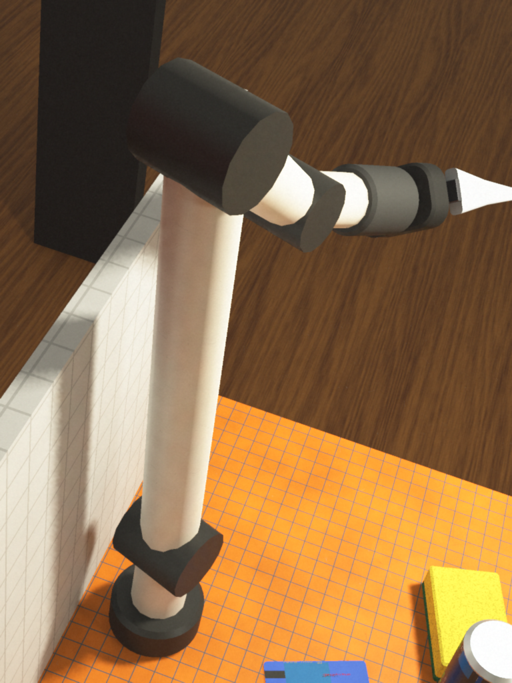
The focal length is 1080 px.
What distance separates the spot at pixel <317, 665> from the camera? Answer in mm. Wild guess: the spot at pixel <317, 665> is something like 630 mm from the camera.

880 mm

